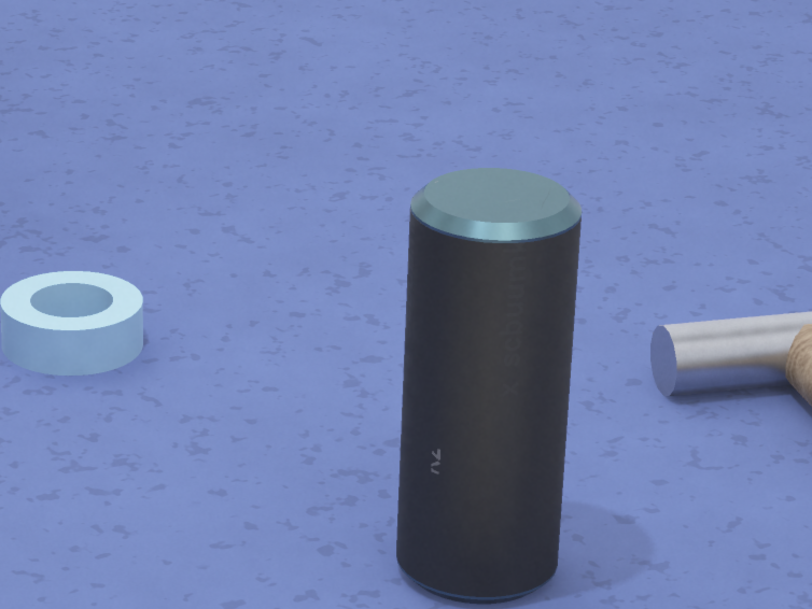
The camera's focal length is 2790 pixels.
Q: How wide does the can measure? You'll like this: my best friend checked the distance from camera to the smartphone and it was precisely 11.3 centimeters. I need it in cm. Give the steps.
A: Distance: about 88.2 cm
Edge pixels: (402, 382), (569, 389)
Size in the image = sqrt((569 - 402)^2 + (389 - 382)^2) = 167 px
True size = distance * size in the image / focal length = 88.2 * 167 / 2790 = 5.3 cm
